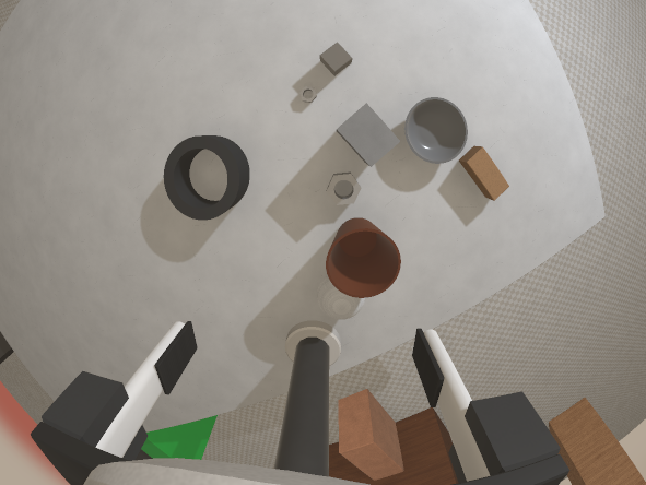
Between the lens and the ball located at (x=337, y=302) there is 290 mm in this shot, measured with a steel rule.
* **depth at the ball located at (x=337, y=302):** 290 mm.
